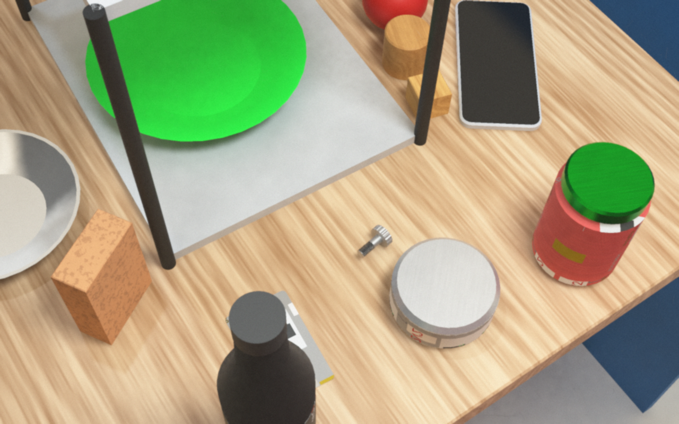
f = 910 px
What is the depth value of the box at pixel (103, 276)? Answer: Somewhere near 0.647 m.
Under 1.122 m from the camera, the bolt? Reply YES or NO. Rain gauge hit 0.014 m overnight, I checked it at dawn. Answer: YES
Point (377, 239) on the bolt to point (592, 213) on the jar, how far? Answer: They're about 0.18 m apart.
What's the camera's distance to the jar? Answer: The camera is 0.655 m from the jar.
